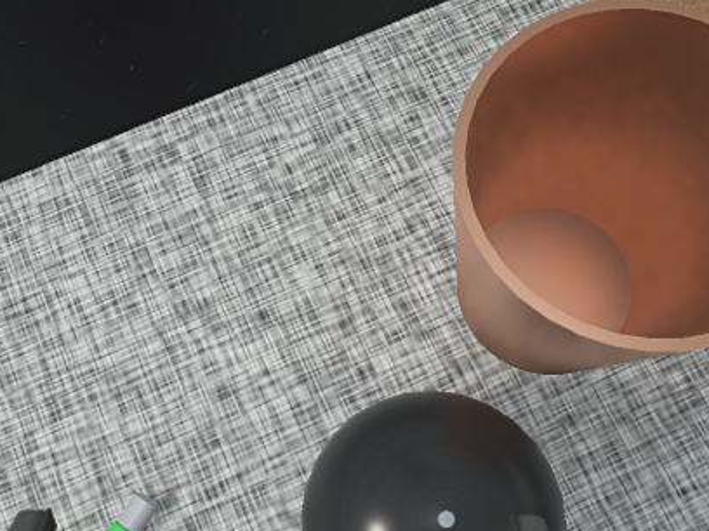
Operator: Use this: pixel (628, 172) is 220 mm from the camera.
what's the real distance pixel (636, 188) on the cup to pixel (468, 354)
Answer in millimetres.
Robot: 67 mm
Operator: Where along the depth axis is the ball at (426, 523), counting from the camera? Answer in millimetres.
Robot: 159 mm
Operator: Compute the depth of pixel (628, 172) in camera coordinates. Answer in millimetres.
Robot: 220 mm
